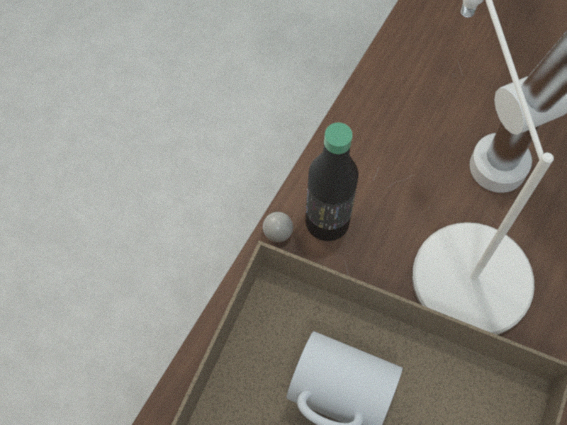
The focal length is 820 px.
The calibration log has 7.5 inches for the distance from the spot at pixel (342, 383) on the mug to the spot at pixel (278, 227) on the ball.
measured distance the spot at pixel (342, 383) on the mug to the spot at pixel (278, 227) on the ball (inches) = 7.5
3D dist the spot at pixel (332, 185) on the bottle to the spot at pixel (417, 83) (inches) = 10.4
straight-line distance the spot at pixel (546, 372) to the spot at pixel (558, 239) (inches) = 6.3
